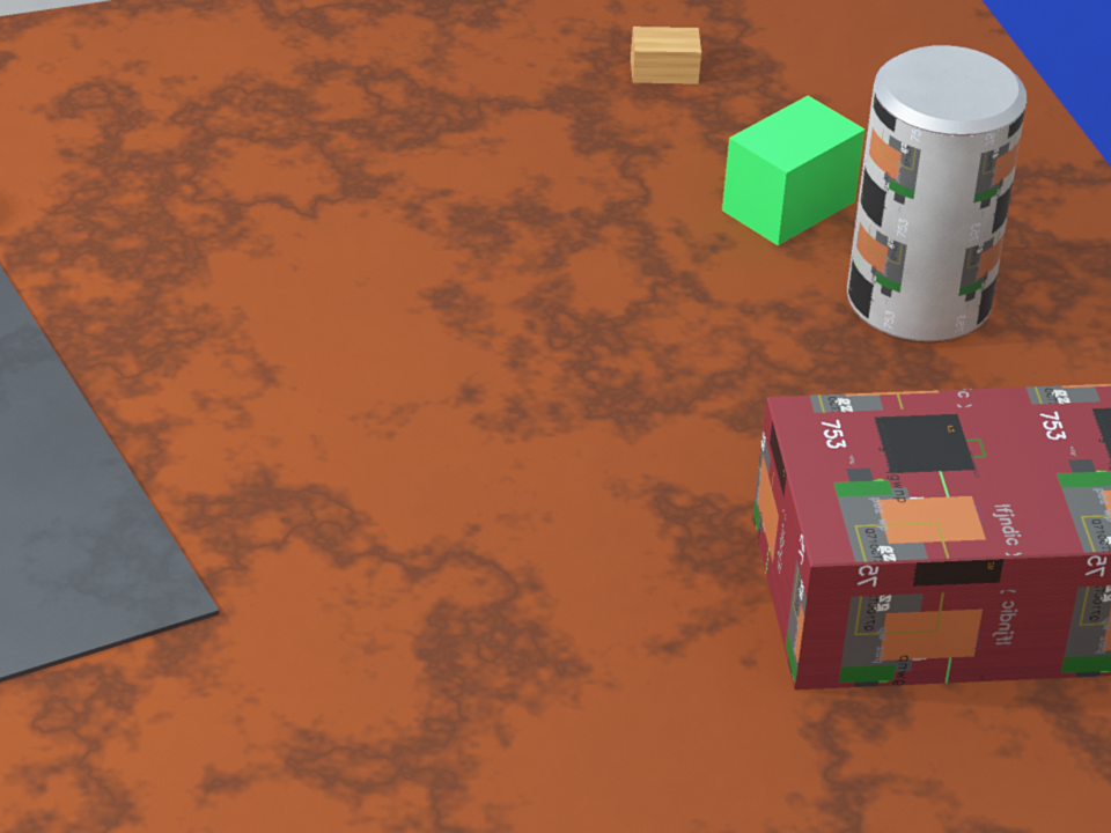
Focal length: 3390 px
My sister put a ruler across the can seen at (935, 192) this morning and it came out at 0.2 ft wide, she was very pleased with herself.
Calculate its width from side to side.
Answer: 0.2 ft
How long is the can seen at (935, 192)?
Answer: 0.4 ft
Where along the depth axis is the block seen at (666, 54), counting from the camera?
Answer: 5.1 ft
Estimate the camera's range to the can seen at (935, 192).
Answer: 4.5 ft
